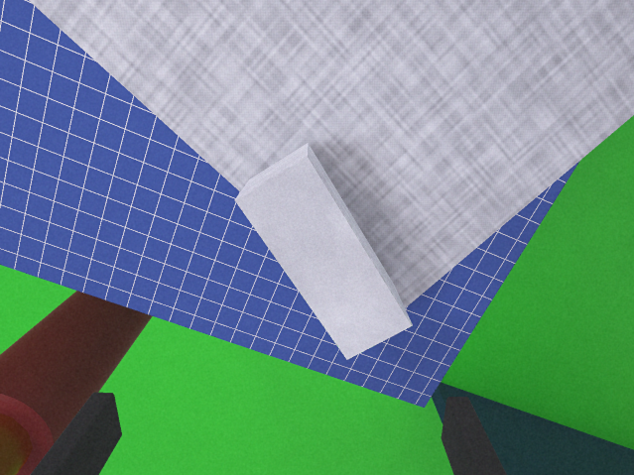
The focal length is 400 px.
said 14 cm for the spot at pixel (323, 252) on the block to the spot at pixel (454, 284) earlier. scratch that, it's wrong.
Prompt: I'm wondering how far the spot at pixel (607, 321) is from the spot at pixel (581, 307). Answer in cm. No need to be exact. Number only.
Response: 9

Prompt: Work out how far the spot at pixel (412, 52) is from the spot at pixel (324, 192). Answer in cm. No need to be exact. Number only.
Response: 11

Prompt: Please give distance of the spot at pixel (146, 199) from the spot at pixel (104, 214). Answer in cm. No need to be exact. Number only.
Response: 3

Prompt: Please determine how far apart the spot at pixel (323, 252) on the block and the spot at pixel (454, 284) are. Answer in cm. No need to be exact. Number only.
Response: 13

